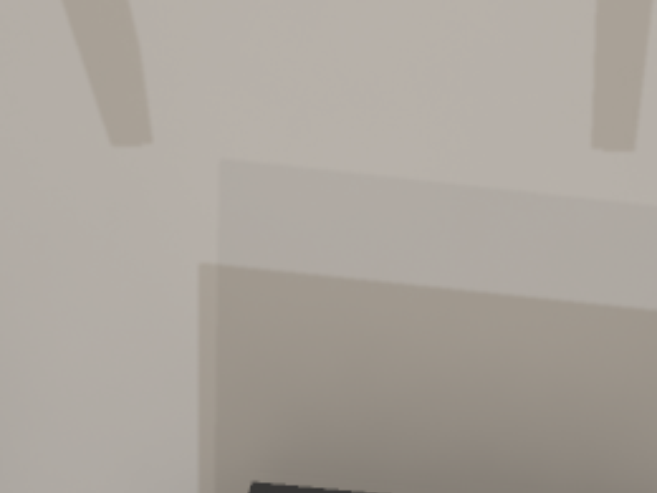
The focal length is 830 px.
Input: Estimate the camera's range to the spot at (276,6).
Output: 5 in.
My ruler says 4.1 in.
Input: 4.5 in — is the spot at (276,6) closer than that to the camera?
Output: Yes.
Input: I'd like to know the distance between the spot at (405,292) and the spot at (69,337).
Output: 1.9 in.
